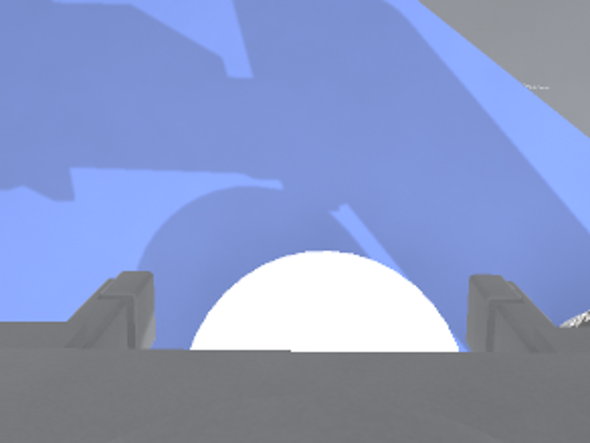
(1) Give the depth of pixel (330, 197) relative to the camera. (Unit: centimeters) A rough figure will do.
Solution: 23
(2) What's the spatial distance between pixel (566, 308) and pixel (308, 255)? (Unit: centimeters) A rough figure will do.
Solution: 10
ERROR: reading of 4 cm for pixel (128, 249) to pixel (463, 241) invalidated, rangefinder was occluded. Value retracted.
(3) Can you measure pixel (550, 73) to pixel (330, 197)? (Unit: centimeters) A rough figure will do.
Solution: 11
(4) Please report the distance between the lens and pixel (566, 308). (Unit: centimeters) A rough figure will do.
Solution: 21
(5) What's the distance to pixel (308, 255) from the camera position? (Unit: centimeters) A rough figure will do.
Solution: 19
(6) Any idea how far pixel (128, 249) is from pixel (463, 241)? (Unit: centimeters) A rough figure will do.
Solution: 13
